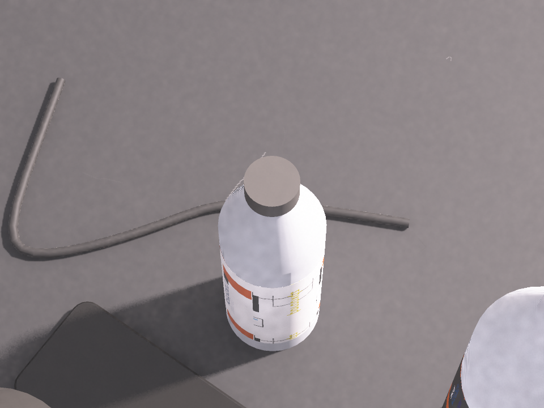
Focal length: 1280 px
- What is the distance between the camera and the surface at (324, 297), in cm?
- 85.1 centimeters
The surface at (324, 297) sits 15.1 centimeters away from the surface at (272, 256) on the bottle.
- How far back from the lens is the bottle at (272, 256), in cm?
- 71 centimeters
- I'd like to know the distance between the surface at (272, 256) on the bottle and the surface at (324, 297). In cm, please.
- 15.1 centimeters
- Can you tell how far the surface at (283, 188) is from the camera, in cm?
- 67.9 centimeters
